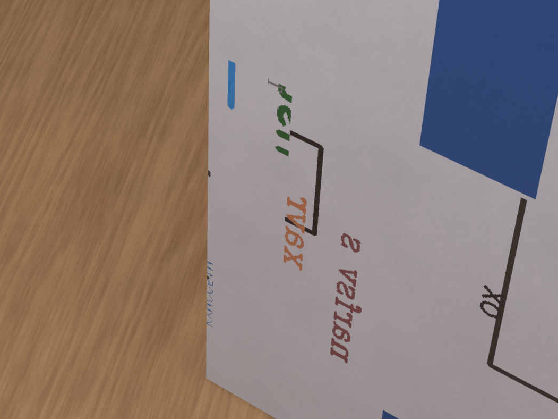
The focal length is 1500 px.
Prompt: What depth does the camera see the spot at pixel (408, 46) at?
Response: 32.3 cm

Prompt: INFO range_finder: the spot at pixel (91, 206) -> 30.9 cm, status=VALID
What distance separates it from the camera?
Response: 30.9 cm

